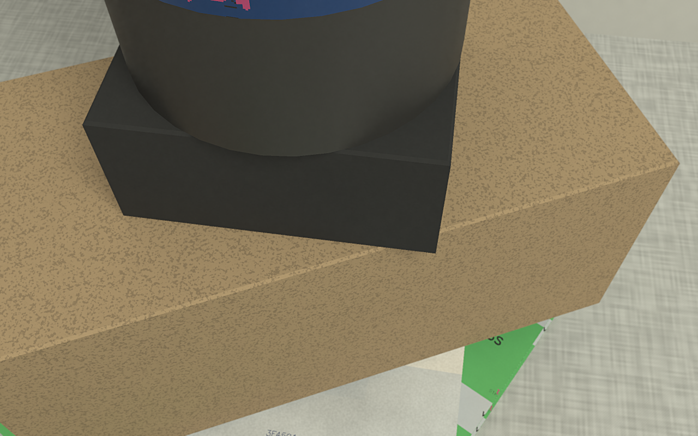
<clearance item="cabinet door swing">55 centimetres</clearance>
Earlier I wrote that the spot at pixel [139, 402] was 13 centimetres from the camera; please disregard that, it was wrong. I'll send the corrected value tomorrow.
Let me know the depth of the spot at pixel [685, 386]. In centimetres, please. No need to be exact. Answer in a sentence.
The camera is separated from the spot at pixel [685, 386] by 31 centimetres.

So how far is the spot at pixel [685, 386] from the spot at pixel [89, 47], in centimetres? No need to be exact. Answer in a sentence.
The Euclidean distance from the spot at pixel [685, 386] to the spot at pixel [89, 47] measures 35 centimetres.

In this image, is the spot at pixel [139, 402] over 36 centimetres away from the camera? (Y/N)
N

